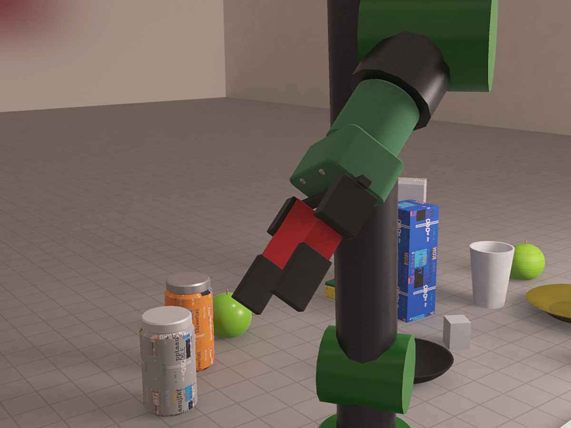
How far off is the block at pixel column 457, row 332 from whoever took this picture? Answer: Roughly 46.1 inches
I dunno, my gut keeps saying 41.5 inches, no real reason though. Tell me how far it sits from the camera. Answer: Roughly 46.1 inches
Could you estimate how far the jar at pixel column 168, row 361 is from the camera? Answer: Roughly 37.6 inches
